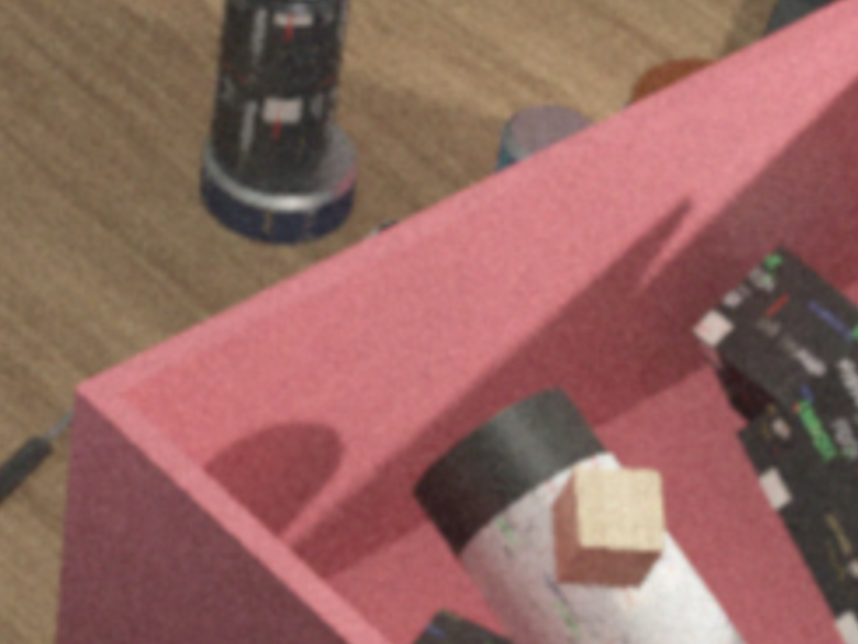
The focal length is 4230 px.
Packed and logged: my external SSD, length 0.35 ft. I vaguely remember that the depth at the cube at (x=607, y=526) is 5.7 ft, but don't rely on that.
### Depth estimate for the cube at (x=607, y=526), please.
about 6.3 ft

